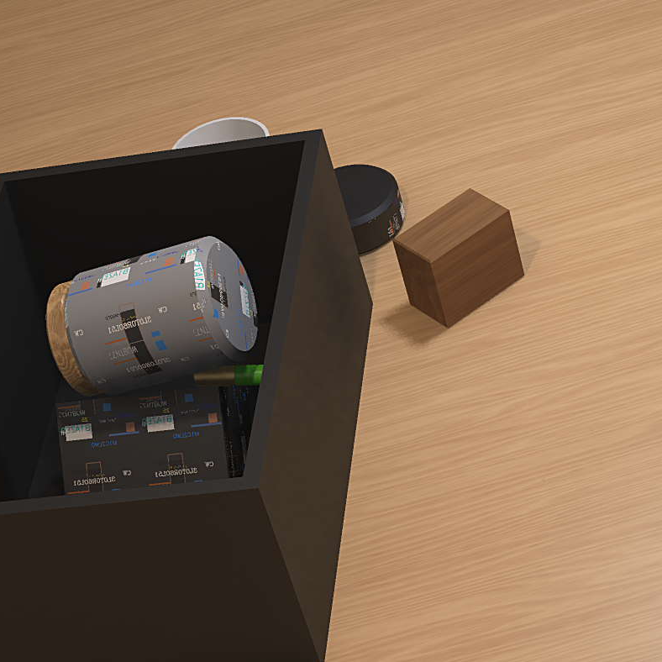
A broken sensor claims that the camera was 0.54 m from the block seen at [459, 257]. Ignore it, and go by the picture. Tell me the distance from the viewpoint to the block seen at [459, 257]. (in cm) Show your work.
Physical size ~ 9.7 cm
Opposite edges: (407, 292), (511, 222)
Size in the image = sqrt((511 - 407)**2 + (292 - 222)**2) = 125 px
Focal length ~ 2330 px
Depth = focal length * physical size / size in the image = 2330 * 9.7 / 125 = 180.8 cm
